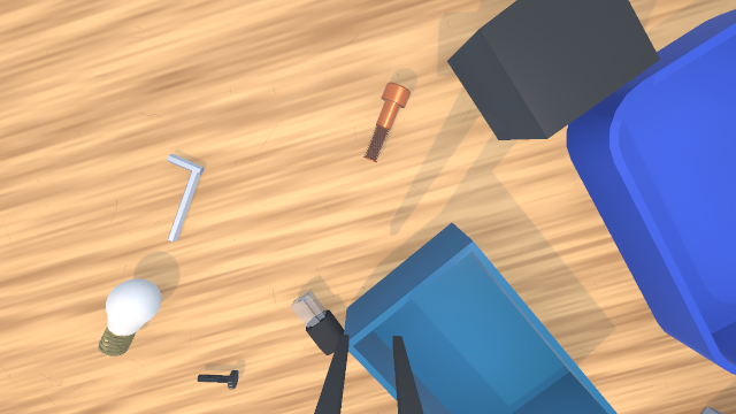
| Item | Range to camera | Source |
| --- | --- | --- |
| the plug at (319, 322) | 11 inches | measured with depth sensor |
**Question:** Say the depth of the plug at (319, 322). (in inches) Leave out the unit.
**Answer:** 11

